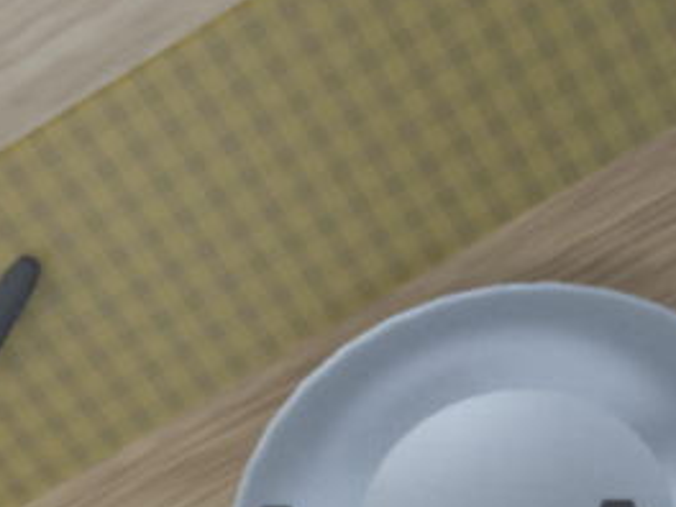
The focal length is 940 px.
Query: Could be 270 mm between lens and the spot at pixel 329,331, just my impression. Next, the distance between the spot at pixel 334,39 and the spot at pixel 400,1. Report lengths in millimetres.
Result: 21 mm
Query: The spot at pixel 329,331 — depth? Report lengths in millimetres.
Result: 278 mm
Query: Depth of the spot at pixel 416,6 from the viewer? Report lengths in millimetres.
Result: 255 mm
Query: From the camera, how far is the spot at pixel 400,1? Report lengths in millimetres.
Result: 255 mm
